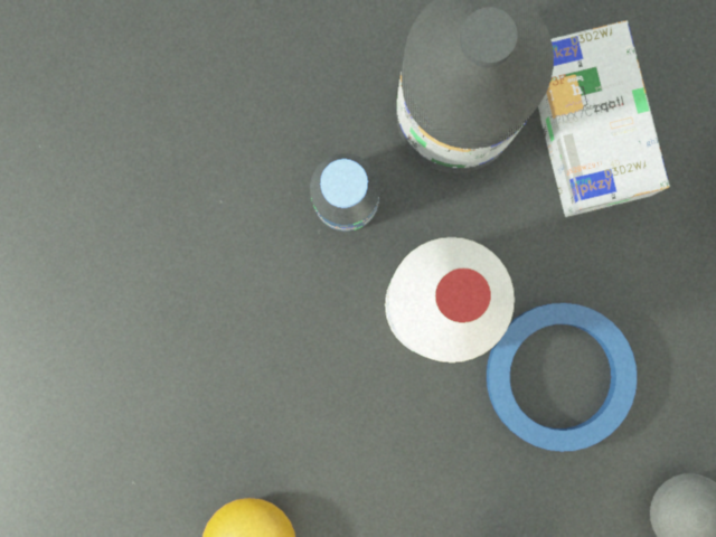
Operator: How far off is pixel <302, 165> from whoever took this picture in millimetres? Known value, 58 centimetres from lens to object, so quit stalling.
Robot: 580
